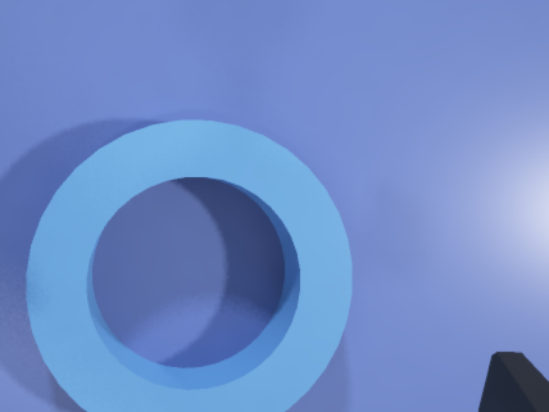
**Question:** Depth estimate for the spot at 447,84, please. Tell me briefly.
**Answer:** 25.1 cm or so.

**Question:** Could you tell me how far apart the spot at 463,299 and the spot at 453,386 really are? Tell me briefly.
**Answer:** About 3.8 cm, straight-line.

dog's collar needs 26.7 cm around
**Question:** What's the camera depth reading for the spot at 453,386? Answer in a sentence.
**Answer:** Its depth is about 25.9 cm.

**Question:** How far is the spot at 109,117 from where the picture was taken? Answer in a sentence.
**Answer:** That's 22.1 cm.

